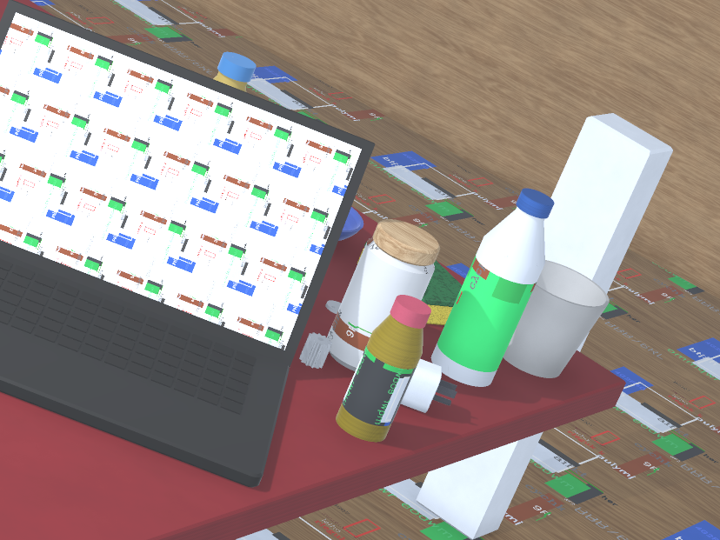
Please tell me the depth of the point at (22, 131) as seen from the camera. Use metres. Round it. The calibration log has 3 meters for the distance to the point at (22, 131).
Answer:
3 meters
